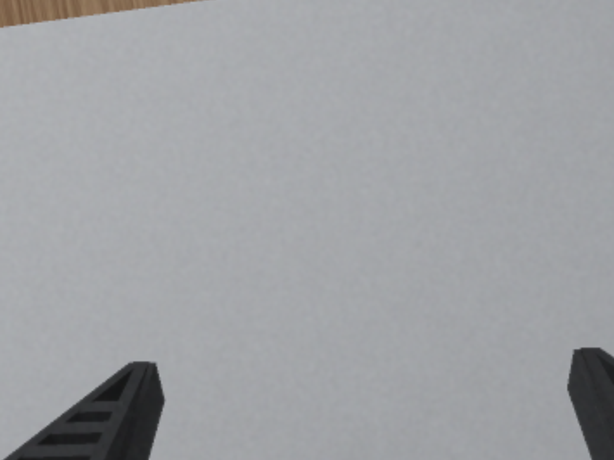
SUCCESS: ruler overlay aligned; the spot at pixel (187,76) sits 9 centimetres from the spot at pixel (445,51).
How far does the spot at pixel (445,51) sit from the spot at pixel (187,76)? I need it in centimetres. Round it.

9 centimetres

